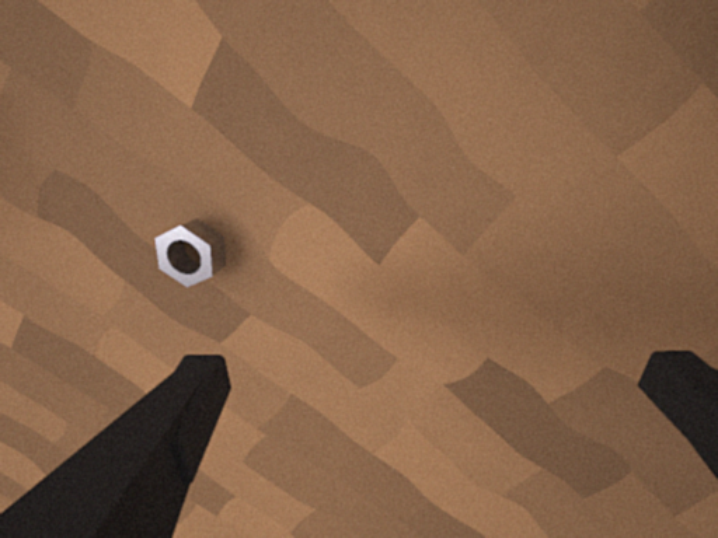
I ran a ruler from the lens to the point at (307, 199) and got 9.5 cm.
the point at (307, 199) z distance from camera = 9.5 cm
